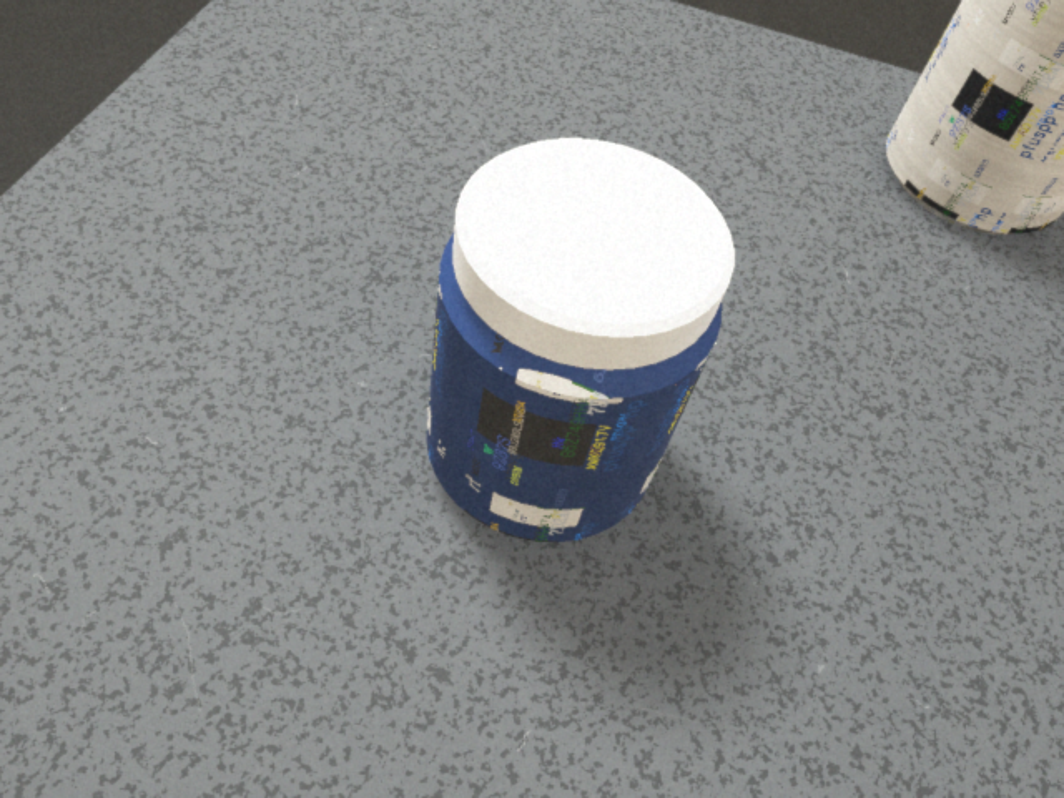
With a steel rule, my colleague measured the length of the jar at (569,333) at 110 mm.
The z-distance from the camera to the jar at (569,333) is 190 mm.
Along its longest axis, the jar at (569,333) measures 110 mm.
